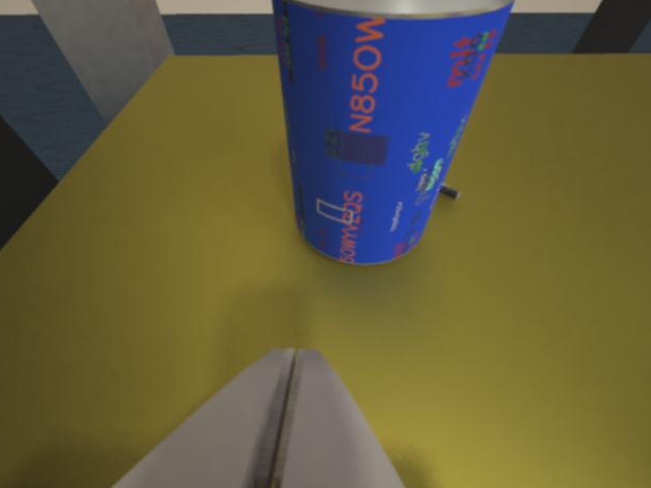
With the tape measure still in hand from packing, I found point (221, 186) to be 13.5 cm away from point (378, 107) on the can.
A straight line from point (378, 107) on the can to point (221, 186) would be 13.5 cm long.
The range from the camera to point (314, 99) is 9.1 cm.
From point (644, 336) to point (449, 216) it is 9.8 cm.
